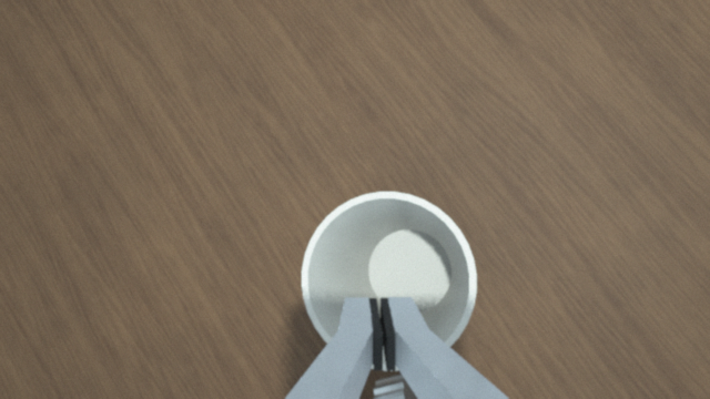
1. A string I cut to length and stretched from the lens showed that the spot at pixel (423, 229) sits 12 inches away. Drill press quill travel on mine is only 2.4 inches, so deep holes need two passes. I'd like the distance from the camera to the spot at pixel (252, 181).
Around 13.7 inches
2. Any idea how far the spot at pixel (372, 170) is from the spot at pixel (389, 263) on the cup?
Around 2.4 inches
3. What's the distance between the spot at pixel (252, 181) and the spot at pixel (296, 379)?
Around 5.3 inches
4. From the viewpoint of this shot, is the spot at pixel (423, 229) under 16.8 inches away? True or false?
True
